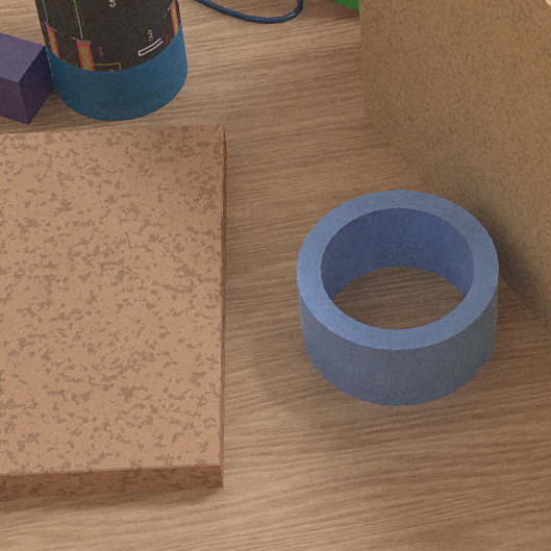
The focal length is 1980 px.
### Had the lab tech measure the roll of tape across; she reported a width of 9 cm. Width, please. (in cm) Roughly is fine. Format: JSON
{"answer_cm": 9}

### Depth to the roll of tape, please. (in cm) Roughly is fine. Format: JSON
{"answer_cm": 95}

